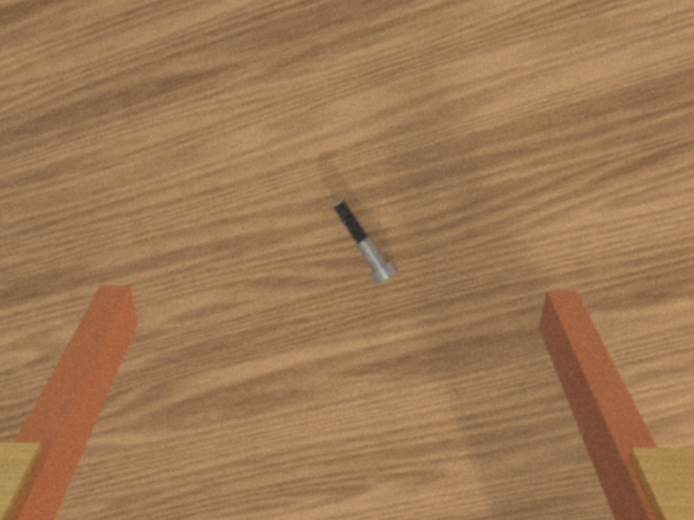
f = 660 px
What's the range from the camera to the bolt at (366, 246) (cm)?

Around 28.3 centimetres.

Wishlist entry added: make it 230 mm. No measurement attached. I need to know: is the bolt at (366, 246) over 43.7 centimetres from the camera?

no

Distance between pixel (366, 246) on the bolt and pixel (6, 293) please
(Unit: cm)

Roughly 18.2 centimetres in a straight line.

